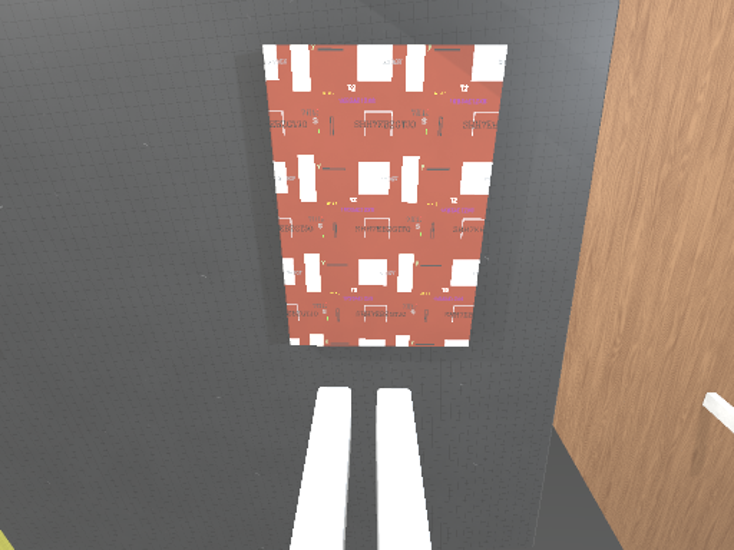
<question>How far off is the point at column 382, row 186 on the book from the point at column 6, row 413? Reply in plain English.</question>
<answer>The point at column 382, row 186 on the book and the point at column 6, row 413 are 48.4 cm apart.</answer>
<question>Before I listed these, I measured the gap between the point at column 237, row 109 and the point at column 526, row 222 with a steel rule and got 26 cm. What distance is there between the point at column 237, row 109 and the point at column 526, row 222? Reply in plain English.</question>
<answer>The straight-line distance between the point at column 237, row 109 and the point at column 526, row 222 is 26 cm.</answer>
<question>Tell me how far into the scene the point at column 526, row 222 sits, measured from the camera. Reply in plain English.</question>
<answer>The point at column 526, row 222 sits 33.8 cm from the camera.</answer>
